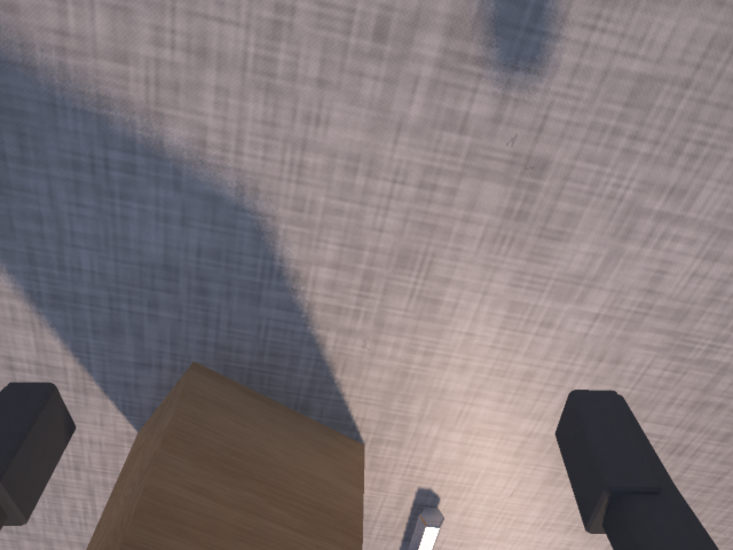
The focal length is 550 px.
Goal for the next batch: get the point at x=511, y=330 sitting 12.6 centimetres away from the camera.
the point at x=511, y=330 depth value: 15 centimetres
